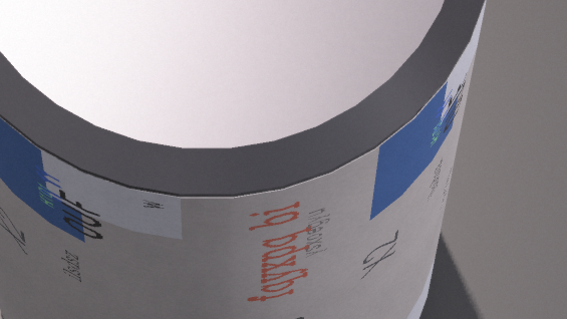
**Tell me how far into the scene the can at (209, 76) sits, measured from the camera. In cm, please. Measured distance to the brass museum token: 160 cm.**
35 cm

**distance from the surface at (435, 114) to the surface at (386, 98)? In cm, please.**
1.3 cm

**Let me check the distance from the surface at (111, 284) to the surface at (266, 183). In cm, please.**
4.4 cm

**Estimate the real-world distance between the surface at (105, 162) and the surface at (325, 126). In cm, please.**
2.5 cm

